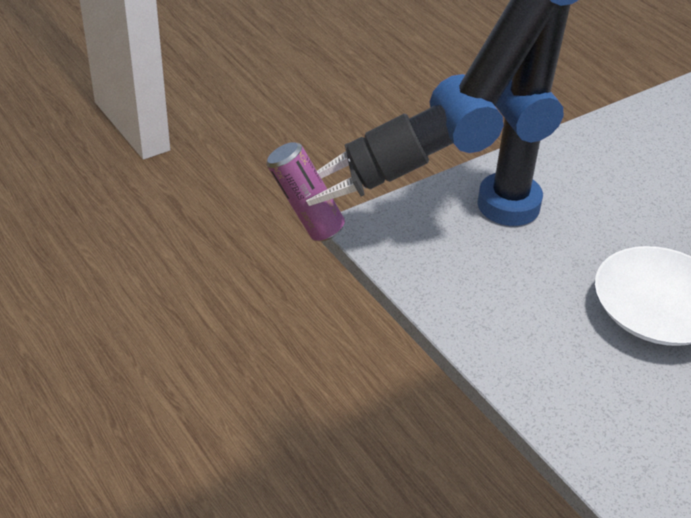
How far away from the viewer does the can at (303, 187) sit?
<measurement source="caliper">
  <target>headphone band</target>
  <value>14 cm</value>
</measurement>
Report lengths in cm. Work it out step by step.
Real size ≈ 14.1 cm
Opposite edges: (279, 147), (333, 236)
Apparent size = √((333 − 279)² + (236 − 147)²) = 104 px
Focal length ≈ 1060 px
Distance from the camera = focal length × real size ÷ apparent size = 1060 × 14.1 ÷ 104 = 143.7 cm
